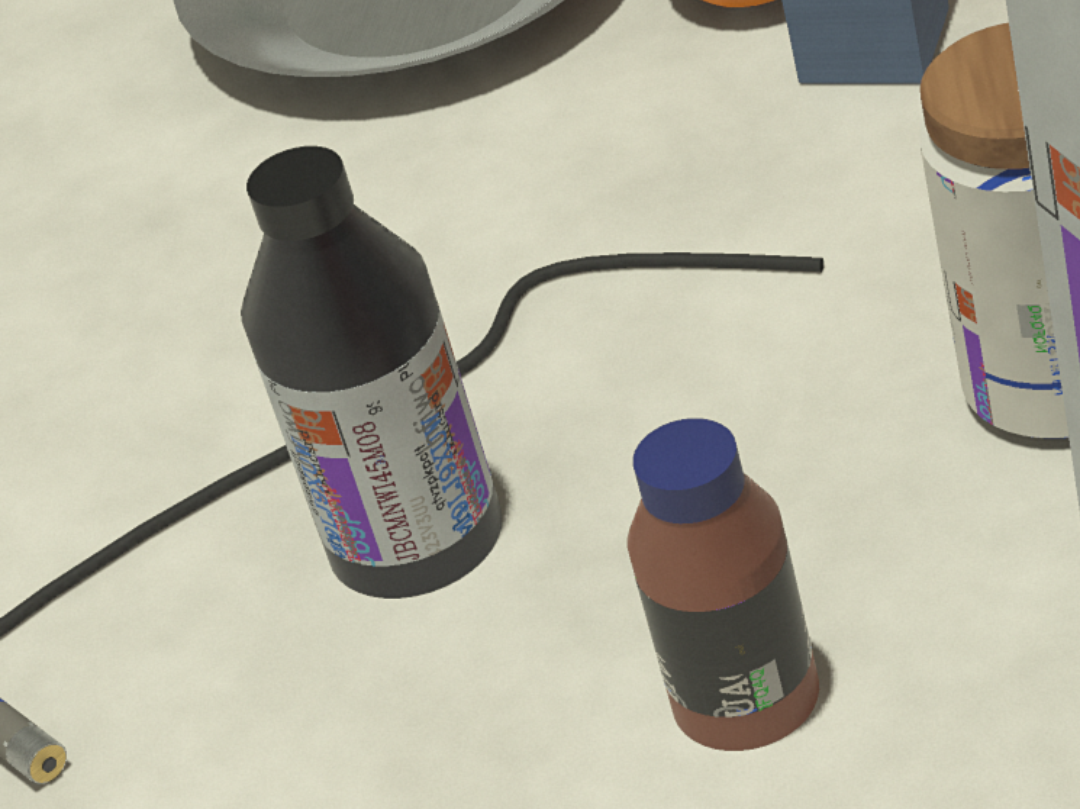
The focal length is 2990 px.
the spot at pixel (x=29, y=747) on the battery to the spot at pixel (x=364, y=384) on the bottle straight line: 6.1 inches
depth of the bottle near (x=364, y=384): 36 inches
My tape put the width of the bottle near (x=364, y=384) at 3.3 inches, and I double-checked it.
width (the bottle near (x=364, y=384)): 3.3 inches
